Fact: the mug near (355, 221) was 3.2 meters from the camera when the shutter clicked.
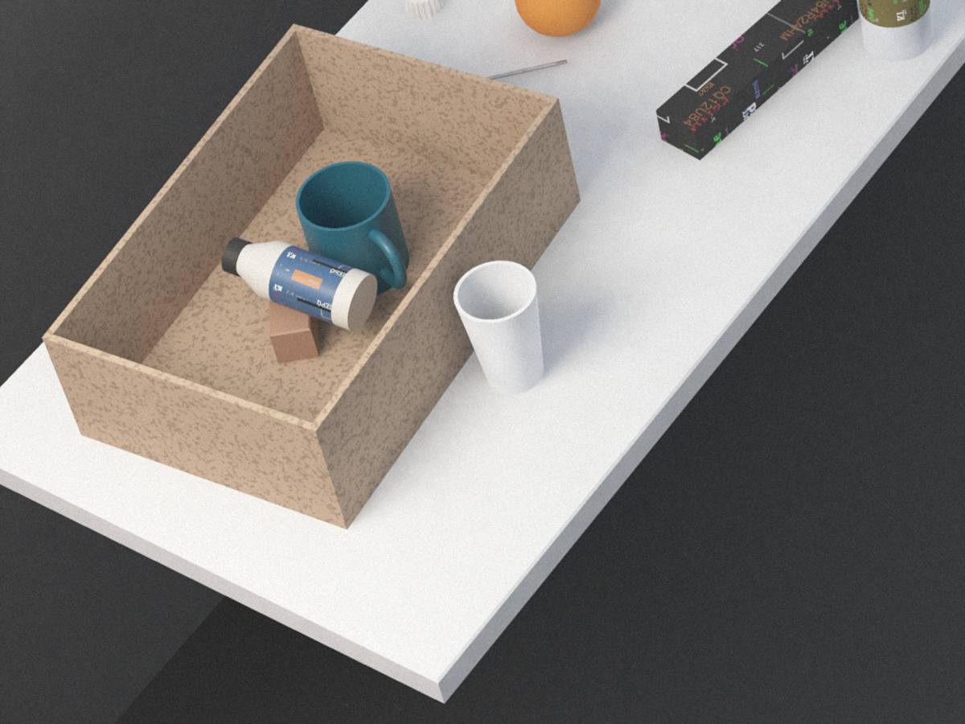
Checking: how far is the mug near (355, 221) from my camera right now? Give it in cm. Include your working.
Depth: about 320.0 cm (given)
Answer: 320.0 cm
